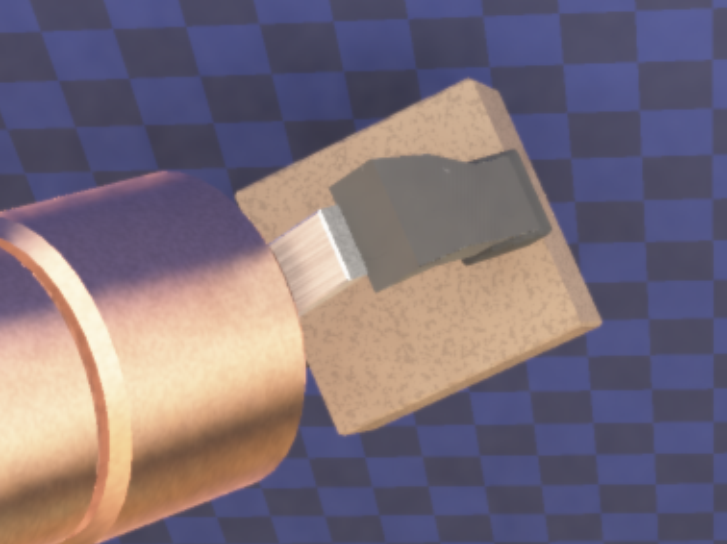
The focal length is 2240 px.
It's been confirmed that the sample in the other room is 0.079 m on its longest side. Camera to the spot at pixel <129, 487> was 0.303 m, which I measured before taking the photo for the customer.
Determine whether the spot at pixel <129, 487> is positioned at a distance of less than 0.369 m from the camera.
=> yep
